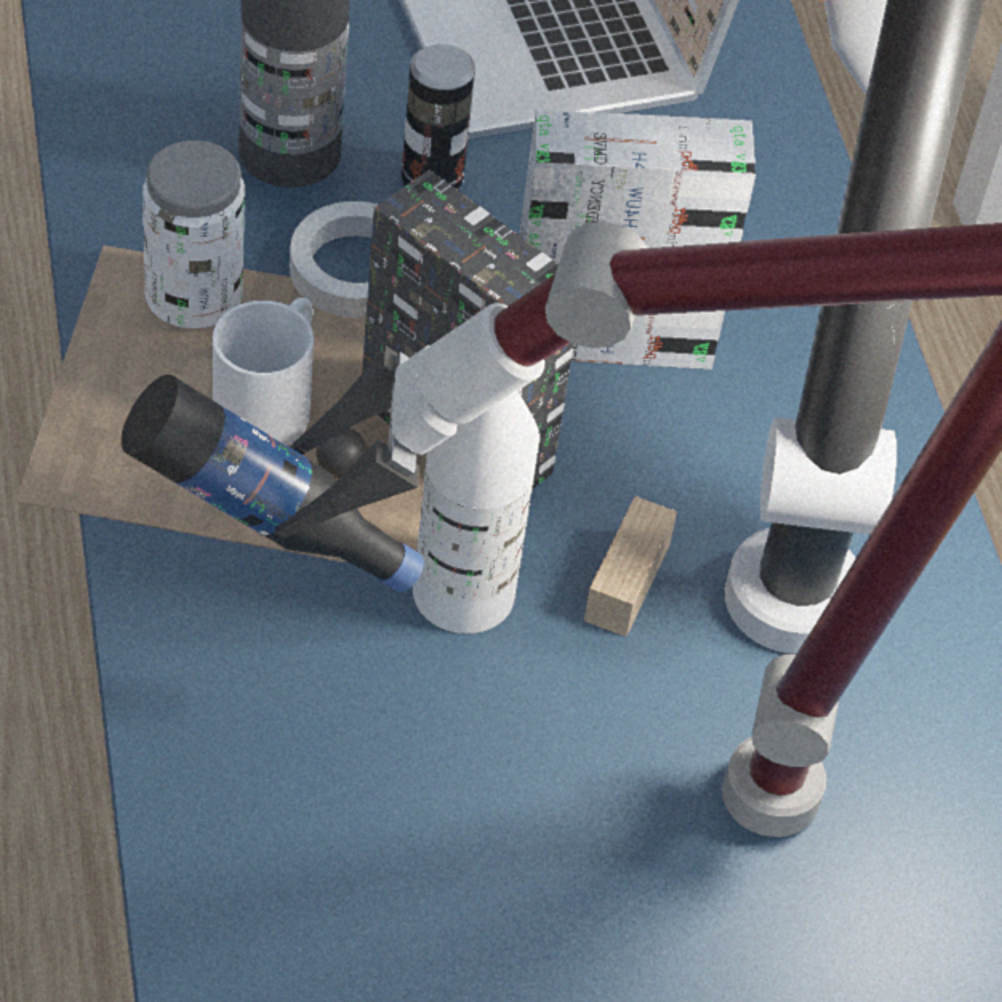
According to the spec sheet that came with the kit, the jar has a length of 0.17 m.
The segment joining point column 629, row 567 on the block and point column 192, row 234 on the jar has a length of 0.47 m.
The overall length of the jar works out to 0.17 m.
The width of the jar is 0.08 m.
